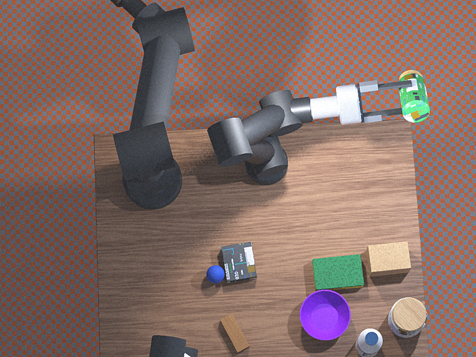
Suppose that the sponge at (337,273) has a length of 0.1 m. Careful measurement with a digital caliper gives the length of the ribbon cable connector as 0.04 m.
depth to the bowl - 3.17 m
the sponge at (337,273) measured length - 0.1 m
